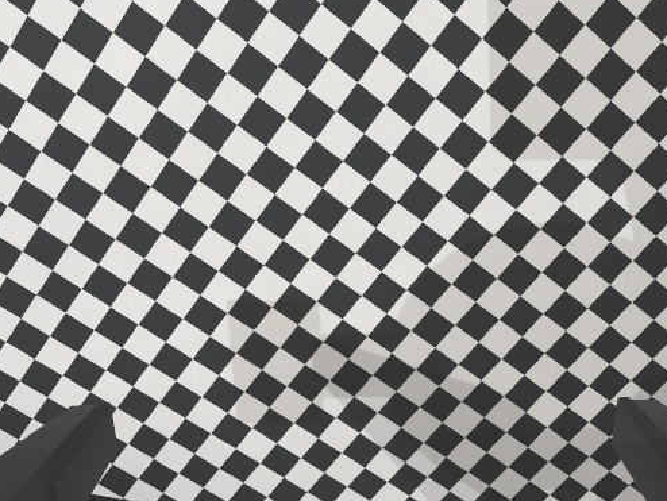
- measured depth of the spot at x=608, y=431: 7.2 in
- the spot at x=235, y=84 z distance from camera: 6.1 in
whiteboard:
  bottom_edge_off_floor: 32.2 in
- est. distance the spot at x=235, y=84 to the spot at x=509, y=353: 3.9 in
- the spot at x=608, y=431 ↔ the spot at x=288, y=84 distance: 5.2 in
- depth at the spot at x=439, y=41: 6 in
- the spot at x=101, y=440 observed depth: 4.1 in
